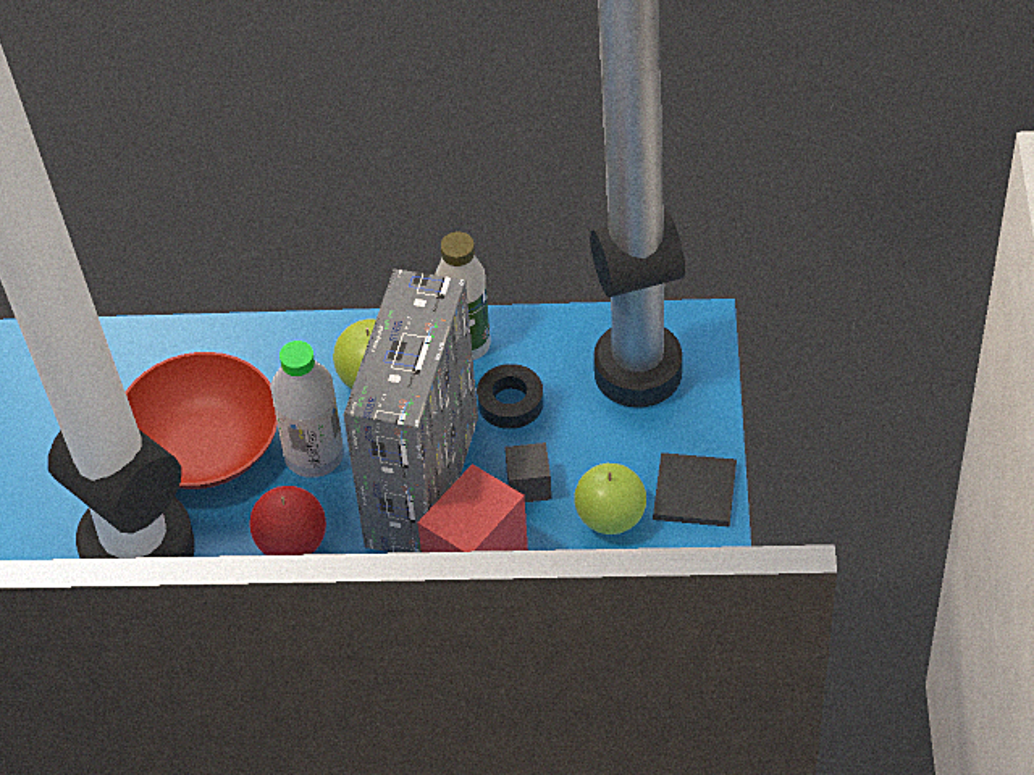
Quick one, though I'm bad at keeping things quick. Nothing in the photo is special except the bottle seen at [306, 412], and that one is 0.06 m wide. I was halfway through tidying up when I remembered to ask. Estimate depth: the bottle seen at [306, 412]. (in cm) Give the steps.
Real size ≈ 6.0 cm (given)
Edges: (277, 413), (336, 403)
Size in the image = √((336 - 277)² + (413 - 403)²) = 60 px
Focal length ≈ 2580 px
Depth = focal length · real size / size in the image = 2580 · 6.0 / 60 = 258.0 cm
